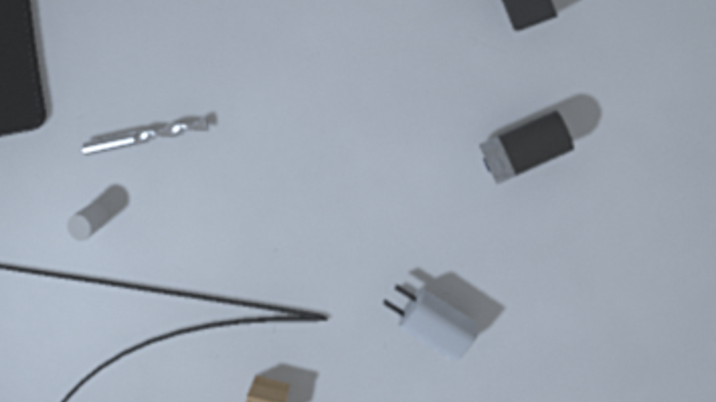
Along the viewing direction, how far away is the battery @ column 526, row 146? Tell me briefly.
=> 34.4 cm, roughly.
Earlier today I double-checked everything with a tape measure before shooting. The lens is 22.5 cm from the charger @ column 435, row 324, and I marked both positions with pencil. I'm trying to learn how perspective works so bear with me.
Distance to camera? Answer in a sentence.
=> It's 22.5 cm away.
